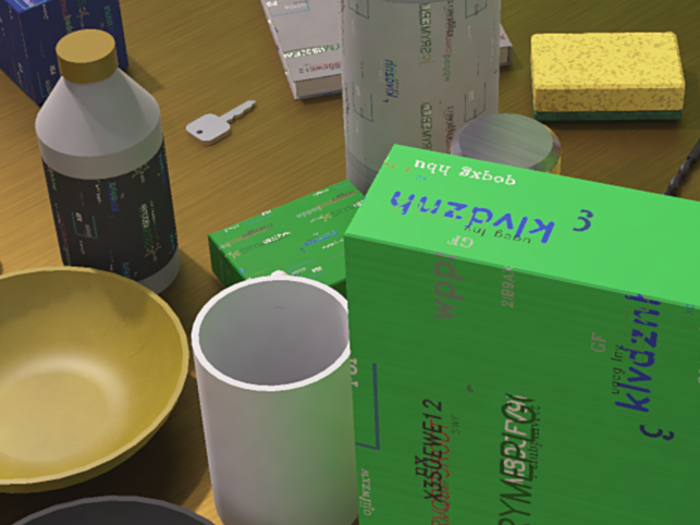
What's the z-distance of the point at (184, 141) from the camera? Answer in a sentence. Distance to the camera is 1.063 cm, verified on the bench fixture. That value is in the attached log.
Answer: I think there's been a mix-up: it looks like 1.063 m, not 1.063 cm.
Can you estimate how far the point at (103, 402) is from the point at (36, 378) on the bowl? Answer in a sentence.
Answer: They're about 0.042 m apart.
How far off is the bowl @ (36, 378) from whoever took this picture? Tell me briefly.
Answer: 0.907 m, roughly.
